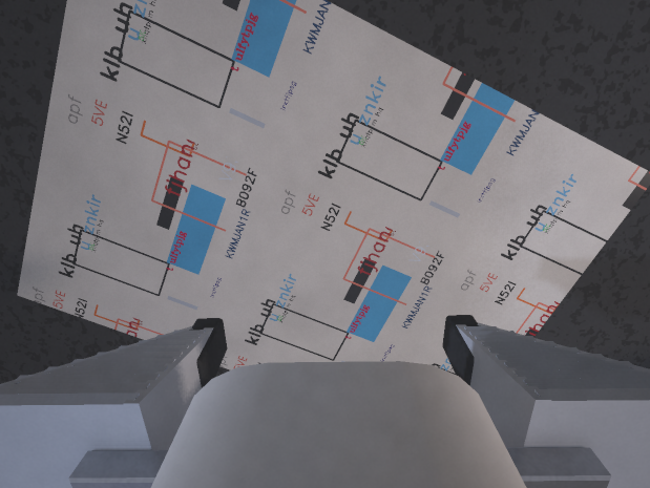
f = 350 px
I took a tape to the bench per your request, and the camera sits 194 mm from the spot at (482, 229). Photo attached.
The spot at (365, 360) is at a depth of 223 mm.
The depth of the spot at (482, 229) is 194 mm.
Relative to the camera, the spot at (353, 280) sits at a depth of 204 mm.
